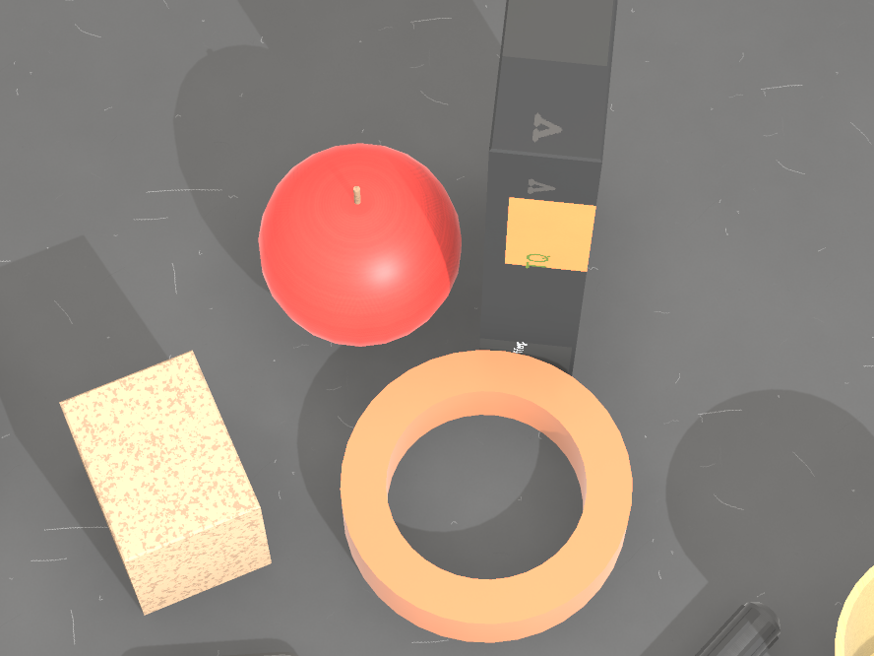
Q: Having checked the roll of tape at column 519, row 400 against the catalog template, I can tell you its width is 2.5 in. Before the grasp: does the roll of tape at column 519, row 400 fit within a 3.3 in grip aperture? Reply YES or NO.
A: YES.
